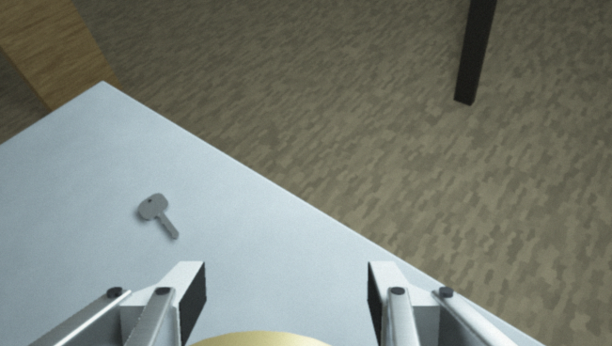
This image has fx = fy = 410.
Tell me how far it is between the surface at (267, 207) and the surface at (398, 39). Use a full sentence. Going straight from the surface at (267, 207) to the surface at (398, 39) covers 75.9 inches.
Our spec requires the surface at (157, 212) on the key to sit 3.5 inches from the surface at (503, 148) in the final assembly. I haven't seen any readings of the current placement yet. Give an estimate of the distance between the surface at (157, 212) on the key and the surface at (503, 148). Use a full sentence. A string stretched from the surface at (157, 212) on the key to the surface at (503, 148) would measure 57.8 inches.
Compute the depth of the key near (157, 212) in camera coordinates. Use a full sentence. The depth of the key near (157, 212) is 14 inches.
